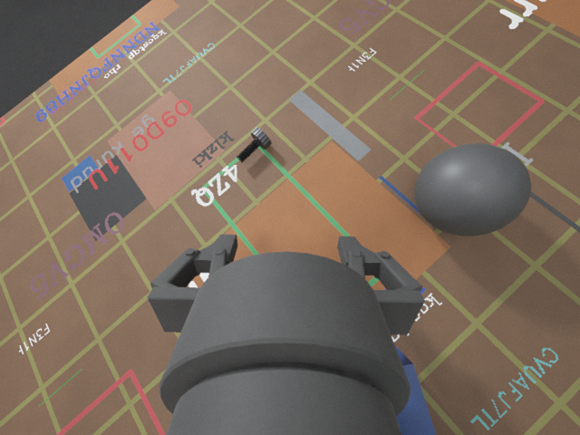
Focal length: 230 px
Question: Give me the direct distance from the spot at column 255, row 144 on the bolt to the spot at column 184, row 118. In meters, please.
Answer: 0.094 m

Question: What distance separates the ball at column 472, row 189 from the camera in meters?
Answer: 0.124 m

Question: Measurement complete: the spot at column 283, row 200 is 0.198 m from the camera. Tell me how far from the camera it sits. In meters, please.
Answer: 0.198 m

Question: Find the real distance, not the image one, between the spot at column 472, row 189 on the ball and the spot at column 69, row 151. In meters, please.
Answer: 0.366 m

